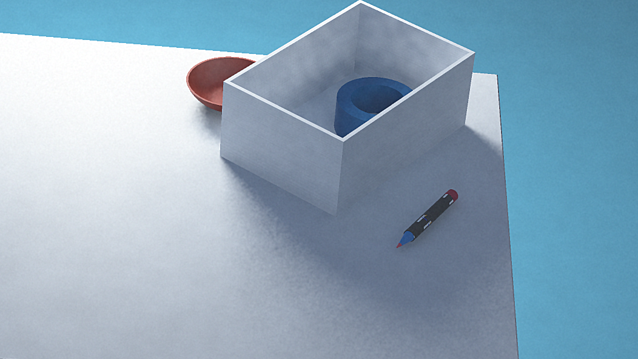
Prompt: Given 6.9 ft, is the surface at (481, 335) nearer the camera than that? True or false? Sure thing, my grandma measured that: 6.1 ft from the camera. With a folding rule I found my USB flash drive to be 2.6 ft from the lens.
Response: true

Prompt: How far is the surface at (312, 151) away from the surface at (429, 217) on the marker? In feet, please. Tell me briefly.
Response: 0.5 ft

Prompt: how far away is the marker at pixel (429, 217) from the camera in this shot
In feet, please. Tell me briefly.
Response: 6.5 ft from the camera.

